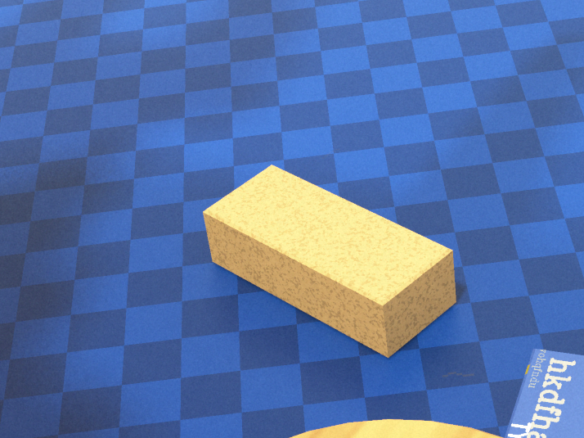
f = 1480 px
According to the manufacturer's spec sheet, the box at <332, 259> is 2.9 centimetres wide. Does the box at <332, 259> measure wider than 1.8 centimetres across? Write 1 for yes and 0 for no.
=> 1
